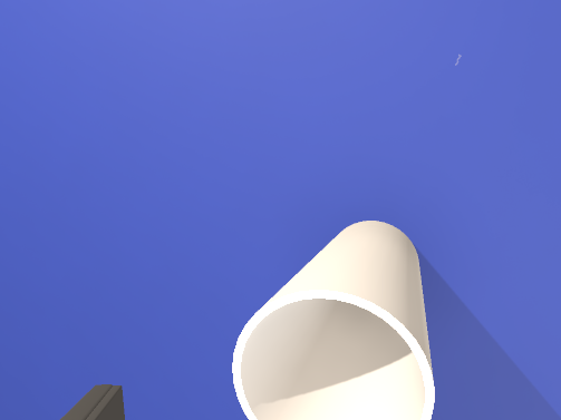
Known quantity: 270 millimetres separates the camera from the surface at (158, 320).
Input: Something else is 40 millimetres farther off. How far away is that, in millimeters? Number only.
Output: 310
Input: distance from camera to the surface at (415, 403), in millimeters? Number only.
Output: 151
